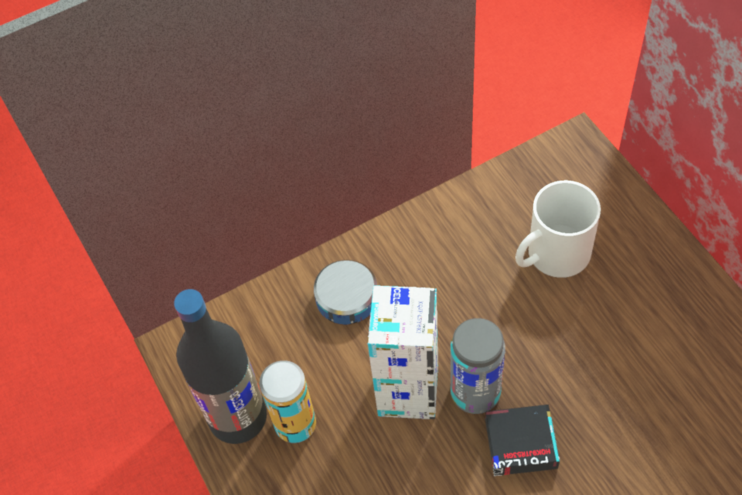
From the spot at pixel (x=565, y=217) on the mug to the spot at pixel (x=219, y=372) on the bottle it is 21.6 inches.
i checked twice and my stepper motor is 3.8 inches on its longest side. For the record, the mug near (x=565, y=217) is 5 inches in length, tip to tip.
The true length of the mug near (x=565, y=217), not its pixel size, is 5 inches.
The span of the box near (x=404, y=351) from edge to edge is 3 inches.
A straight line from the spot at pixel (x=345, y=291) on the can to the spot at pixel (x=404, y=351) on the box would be 9.4 inches long.
